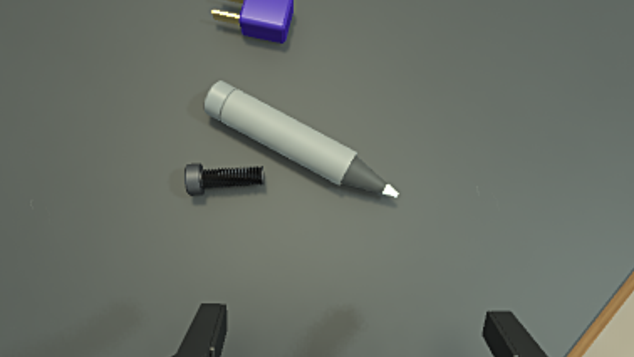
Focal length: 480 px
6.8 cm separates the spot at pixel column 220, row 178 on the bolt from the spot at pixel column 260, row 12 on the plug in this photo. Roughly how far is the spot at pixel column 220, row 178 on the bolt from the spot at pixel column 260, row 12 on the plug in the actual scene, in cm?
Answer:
It comes to 6.8 cm.
